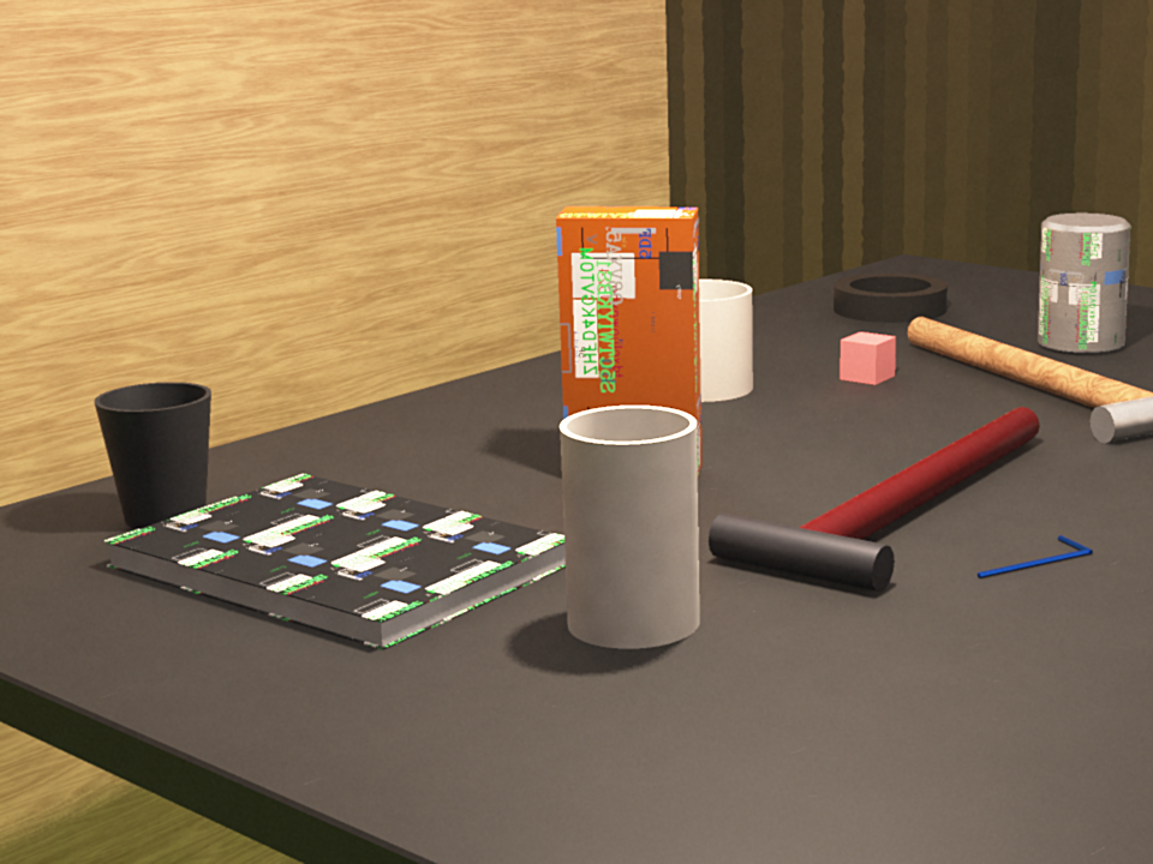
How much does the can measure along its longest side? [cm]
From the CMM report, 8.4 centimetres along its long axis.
8.4
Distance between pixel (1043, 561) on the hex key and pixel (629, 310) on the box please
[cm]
23.1
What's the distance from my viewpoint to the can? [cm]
112.5
